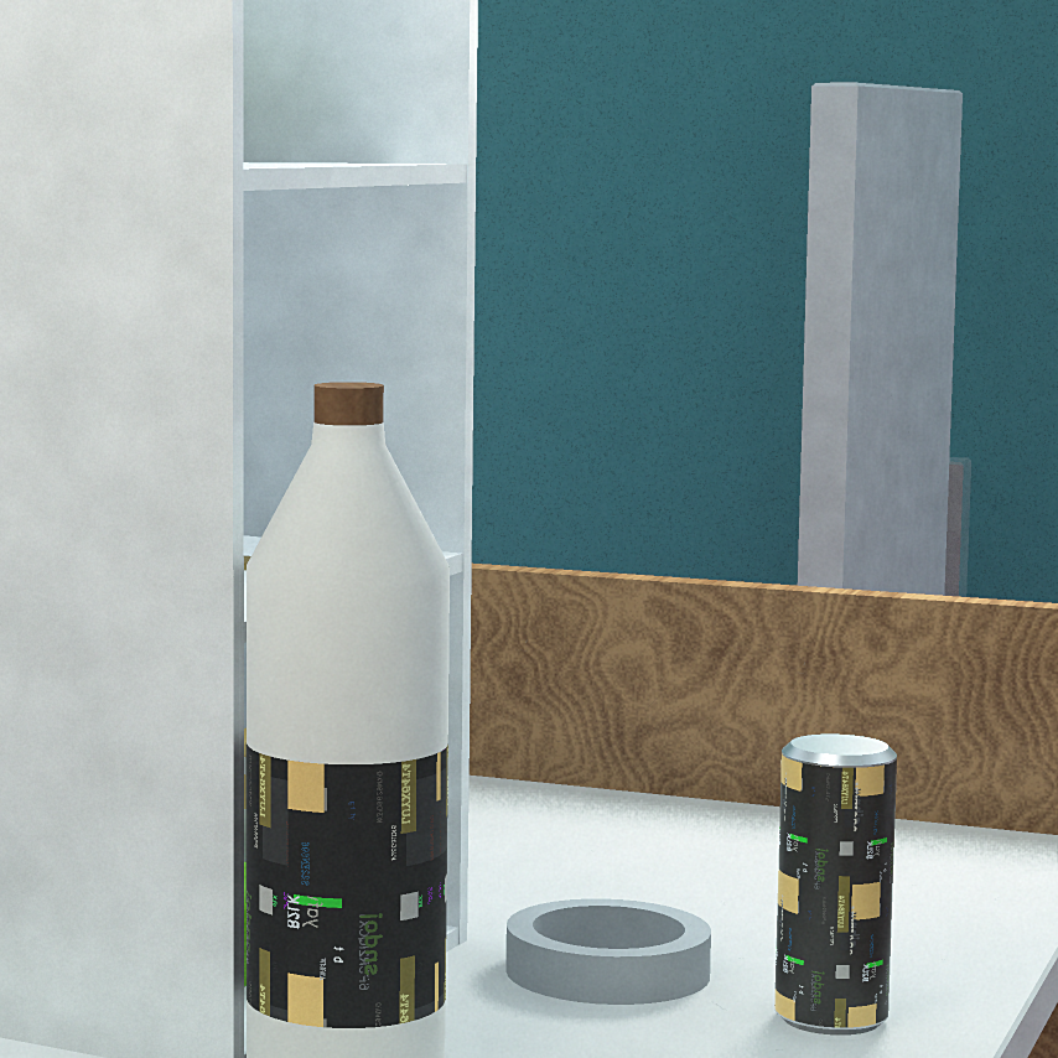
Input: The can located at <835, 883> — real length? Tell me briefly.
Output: Maybe 139 millimetres.
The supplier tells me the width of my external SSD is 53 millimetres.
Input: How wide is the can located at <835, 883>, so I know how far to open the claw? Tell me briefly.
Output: Just about 52 millimetres.
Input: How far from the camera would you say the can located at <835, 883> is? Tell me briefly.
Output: Looks like 1272 millimetres.
